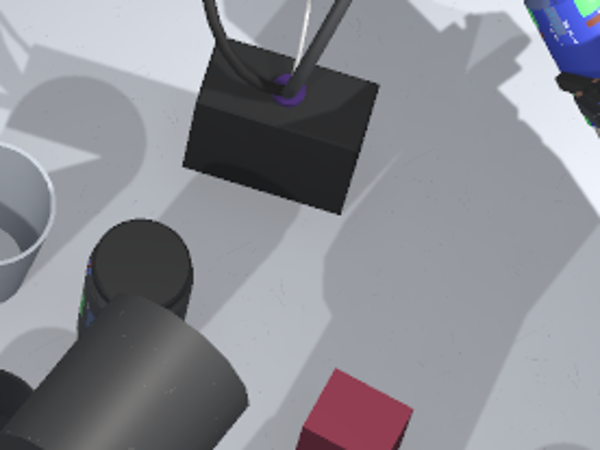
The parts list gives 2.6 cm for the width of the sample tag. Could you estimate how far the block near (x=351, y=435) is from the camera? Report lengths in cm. Looks like 346 centimetres.
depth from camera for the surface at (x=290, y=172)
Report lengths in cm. Approximately 356 centimetres.
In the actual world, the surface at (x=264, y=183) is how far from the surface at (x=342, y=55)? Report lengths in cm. Just about 12 centimetres.
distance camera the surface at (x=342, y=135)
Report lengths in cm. The camera is 350 centimetres from the surface at (x=342, y=135).
